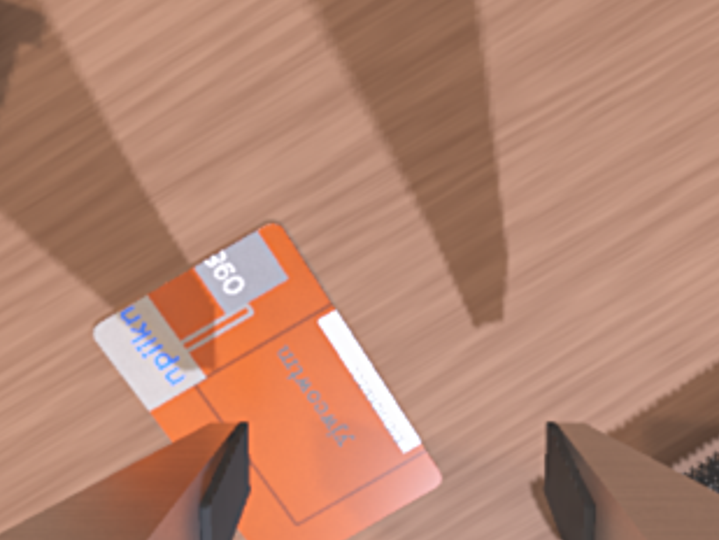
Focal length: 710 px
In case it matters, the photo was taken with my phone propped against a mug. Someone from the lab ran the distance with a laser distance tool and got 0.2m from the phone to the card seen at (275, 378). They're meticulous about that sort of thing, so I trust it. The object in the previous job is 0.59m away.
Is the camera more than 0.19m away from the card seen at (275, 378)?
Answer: yes
